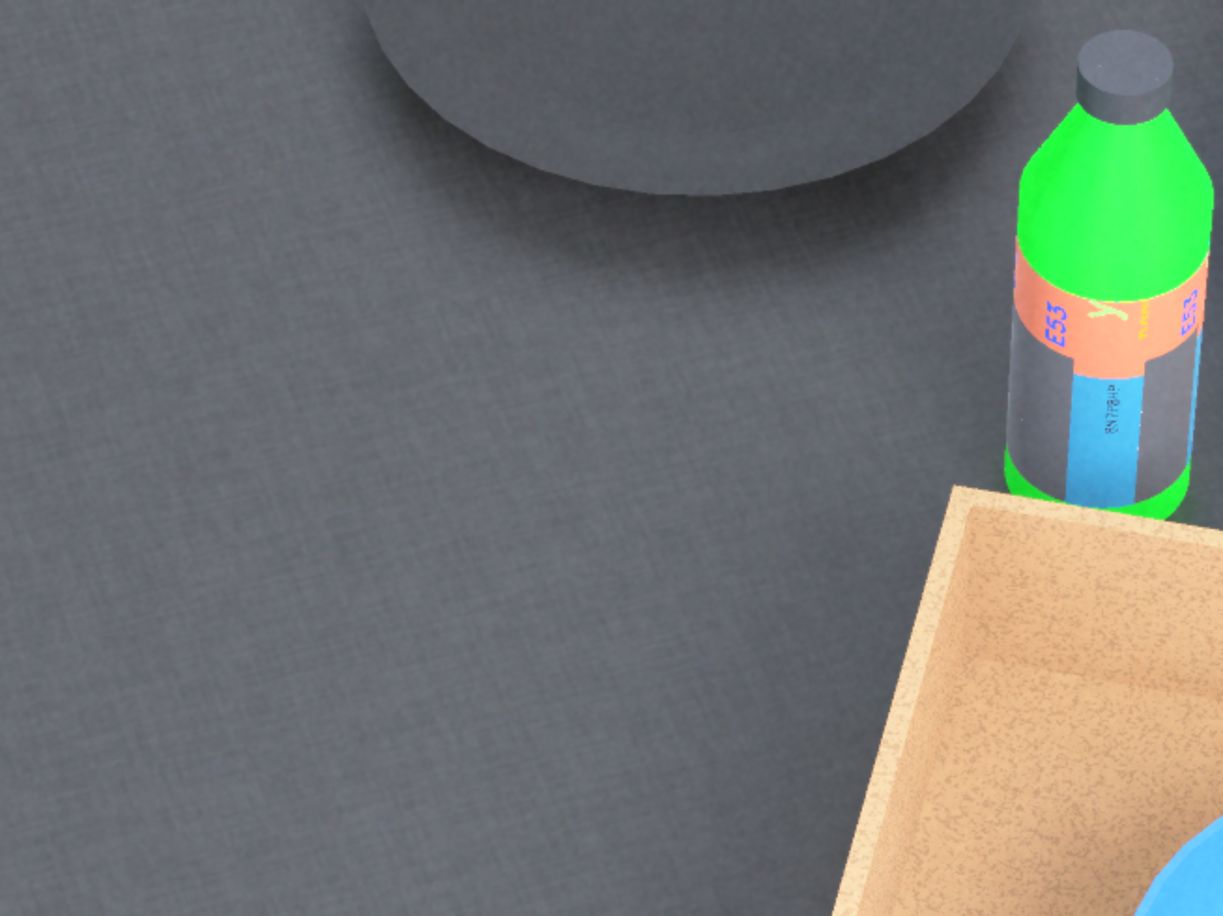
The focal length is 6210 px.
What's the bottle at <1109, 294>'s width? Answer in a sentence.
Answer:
The width across the bottle at <1109, 294> works out to 0.06 m.
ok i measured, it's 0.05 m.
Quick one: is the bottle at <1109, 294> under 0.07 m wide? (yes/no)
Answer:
Yes.
